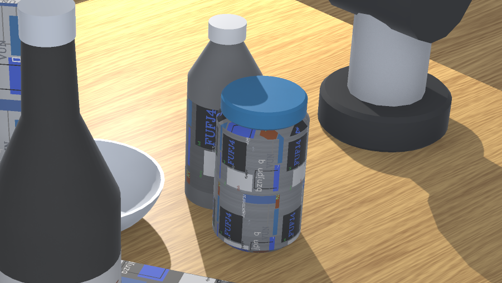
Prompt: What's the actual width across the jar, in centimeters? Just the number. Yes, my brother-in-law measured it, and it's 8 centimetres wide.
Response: 8

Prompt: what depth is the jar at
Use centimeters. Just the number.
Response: 112.9

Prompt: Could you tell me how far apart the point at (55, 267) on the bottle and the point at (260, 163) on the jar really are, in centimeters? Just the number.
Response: 34.6

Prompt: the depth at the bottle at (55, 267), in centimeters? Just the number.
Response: 83.2

